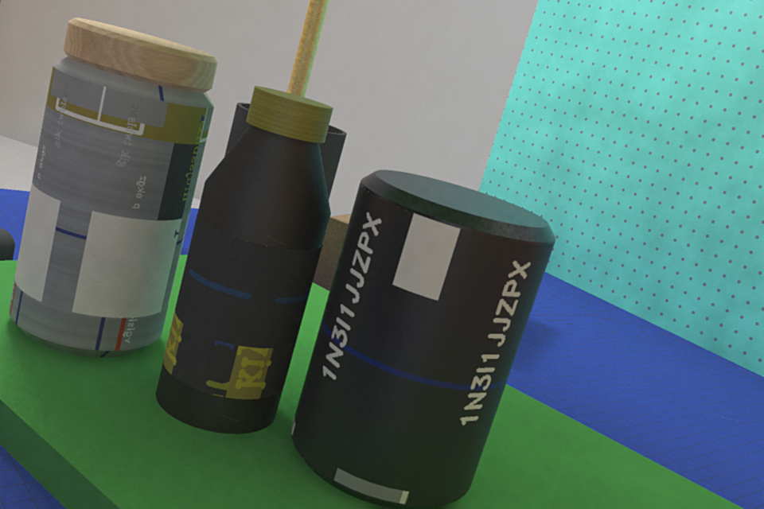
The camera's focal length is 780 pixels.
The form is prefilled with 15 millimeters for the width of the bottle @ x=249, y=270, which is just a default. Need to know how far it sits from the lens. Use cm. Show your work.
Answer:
Real span ≈ 4.7 cm
Edge pixels: (190, 247), (312, 278)
Span in pixels = √((312 - 190)² + (278 - 247)²) = 126 px
Depth = focal length · real span / span in pixels = 780 · 4.7 / 126 = 29.1 cm
